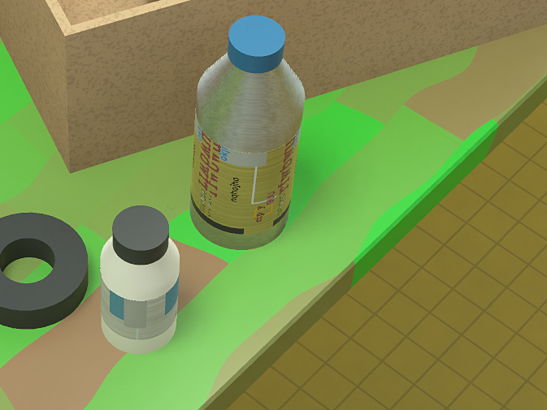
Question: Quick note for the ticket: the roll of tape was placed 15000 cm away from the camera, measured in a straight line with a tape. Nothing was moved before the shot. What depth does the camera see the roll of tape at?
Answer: I think there's been a mix-up: it looks like 89.1 cm, not 15000 cm.

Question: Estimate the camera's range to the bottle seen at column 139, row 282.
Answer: 84.2 cm

